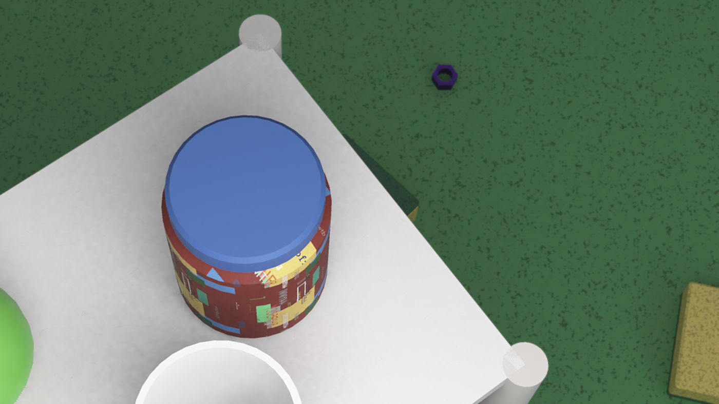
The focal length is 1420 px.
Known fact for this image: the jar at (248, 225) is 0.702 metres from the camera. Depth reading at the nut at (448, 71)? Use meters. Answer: 1.471 metres
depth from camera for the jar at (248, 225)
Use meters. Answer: 0.702 metres
